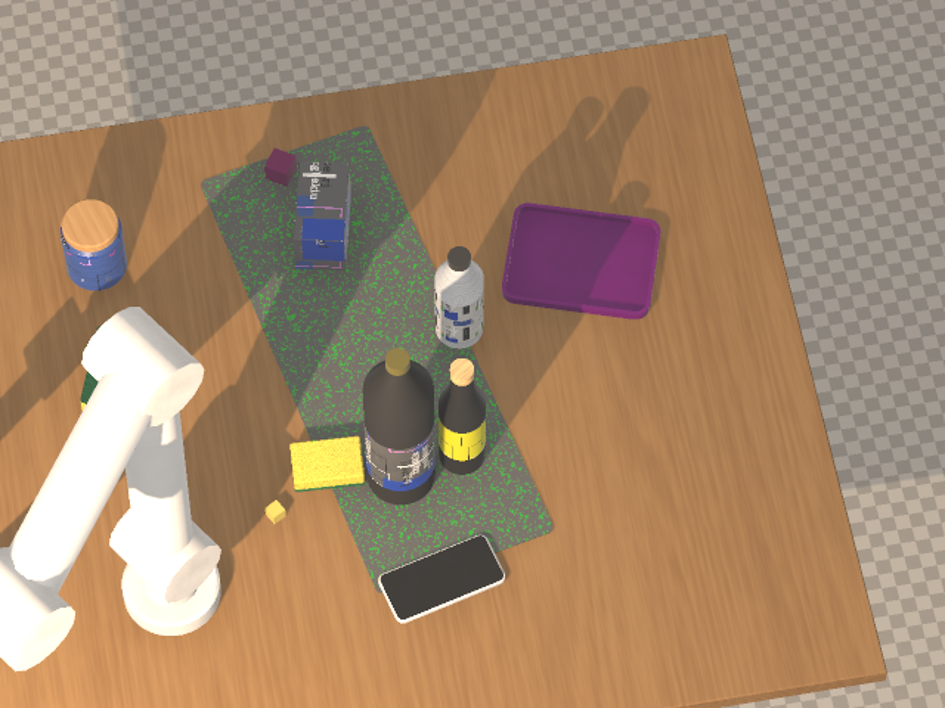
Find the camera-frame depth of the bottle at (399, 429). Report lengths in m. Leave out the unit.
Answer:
4.66
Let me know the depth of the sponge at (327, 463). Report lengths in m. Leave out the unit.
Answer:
4.84
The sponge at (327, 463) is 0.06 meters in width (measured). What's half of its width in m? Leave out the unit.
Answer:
0.03
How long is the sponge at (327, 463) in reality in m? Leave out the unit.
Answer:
0.08
